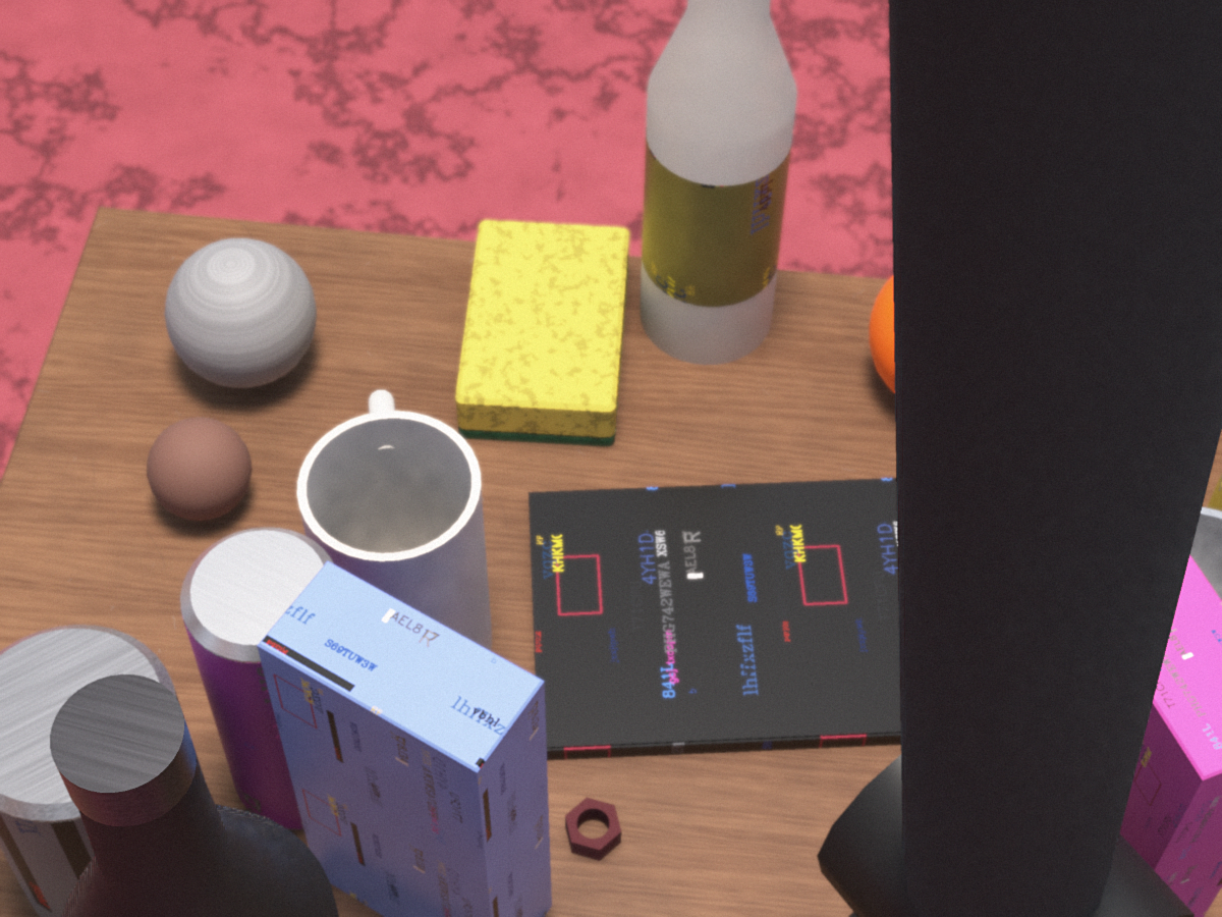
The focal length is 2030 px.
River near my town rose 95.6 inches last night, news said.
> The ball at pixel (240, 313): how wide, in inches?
2.5 inches
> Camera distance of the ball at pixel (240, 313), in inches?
33.2 inches
